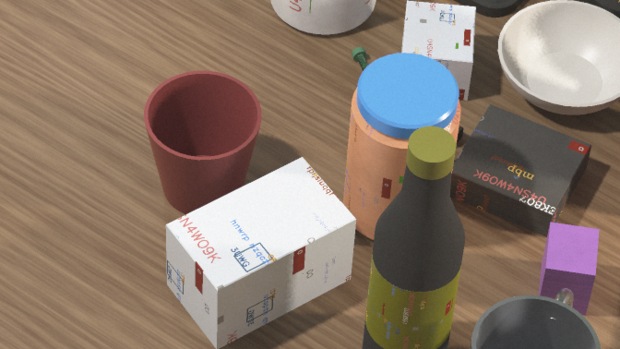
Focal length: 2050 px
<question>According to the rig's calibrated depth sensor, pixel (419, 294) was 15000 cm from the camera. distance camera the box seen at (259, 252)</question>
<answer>approximately 143 cm</answer>
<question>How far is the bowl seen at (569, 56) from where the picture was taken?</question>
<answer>approximately 165 cm</answer>
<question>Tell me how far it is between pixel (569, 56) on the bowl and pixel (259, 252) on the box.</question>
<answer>approximately 36 cm</answer>
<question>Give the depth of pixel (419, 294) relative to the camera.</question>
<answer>About 136 cm, going by the photo. Is 15000 cm a typo?</answer>
